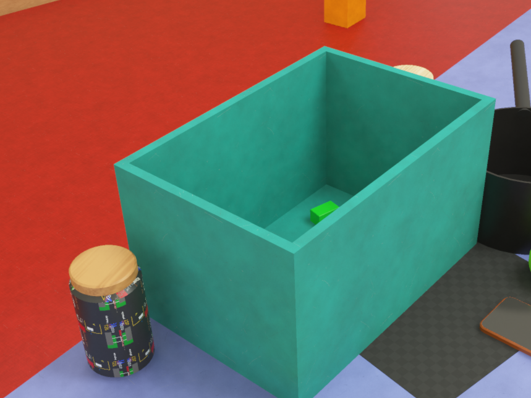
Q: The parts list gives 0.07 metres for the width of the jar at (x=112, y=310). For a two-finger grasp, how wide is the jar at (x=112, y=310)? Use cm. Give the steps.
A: True size = 7.0 cm (from the question)
So the width is 7.0 cm.
